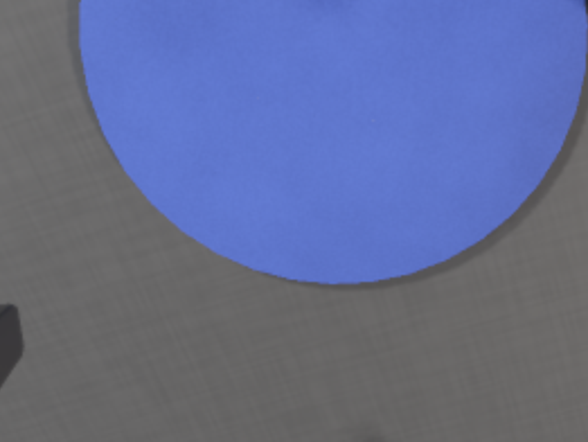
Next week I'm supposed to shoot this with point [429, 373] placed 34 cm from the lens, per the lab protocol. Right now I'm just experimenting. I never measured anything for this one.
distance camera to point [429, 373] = 19.6 cm
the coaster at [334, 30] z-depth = 16.2 cm
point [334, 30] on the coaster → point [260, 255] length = 5.2 cm
